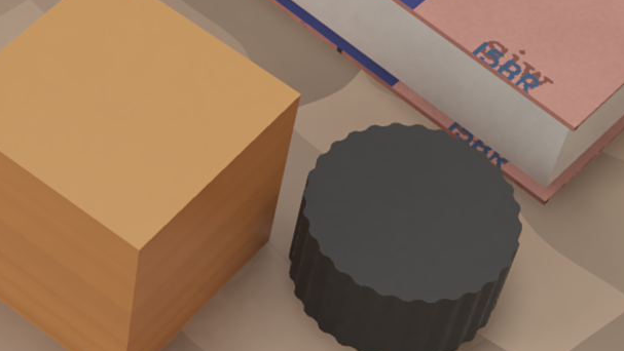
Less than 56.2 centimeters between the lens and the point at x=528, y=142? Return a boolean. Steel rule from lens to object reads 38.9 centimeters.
True
